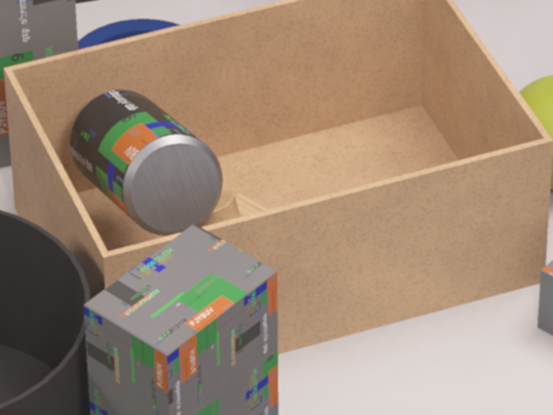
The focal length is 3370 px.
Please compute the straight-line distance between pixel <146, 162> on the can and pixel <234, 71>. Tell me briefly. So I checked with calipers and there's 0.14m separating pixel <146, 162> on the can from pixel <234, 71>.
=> Straight line: 0.14m.
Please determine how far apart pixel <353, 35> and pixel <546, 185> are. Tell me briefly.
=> I get 0.15m.
